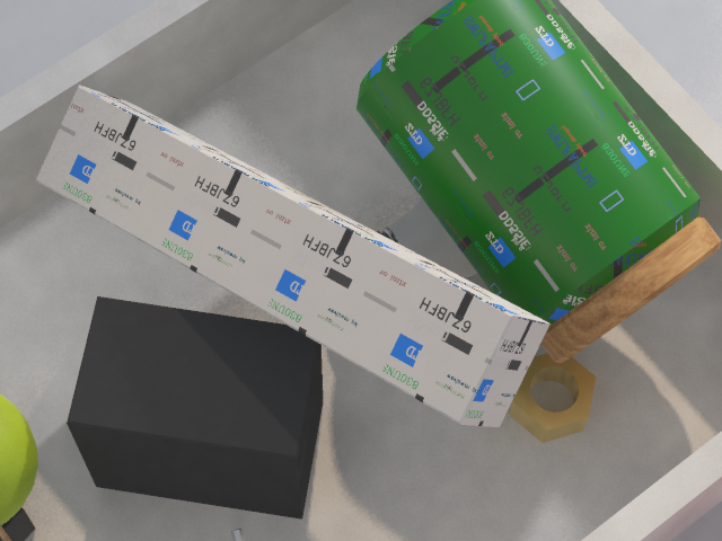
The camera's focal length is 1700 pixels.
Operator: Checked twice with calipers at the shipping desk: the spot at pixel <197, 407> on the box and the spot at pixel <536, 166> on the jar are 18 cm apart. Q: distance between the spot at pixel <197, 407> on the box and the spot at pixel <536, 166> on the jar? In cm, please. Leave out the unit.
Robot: 18
